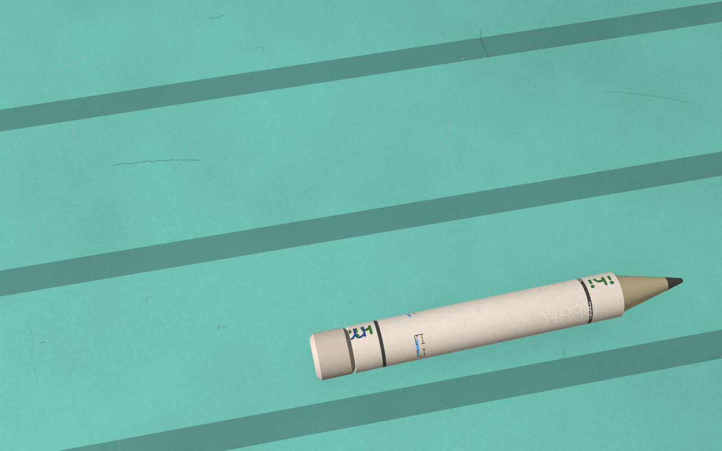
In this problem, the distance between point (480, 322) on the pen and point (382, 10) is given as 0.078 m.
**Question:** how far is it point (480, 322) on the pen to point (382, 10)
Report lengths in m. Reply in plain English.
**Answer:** From what you told me, 0.078 m.

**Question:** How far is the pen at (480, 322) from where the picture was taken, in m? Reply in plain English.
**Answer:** The camera is 0.164 m from the pen at (480, 322).

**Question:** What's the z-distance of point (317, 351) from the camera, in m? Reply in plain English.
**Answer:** It's 0.161 m away.

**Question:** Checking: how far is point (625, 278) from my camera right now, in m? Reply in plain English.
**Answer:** The depth is 0.169 m.

